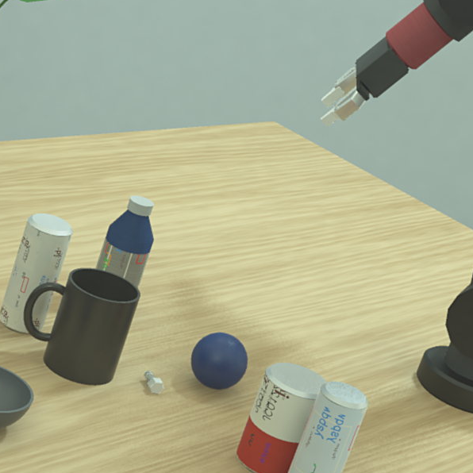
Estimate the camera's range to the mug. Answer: 1.87 meters
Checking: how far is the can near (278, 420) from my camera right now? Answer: 1.81 meters
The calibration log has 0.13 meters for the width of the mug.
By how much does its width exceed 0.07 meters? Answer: 0.06 meters
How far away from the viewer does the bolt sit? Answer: 2.11 meters
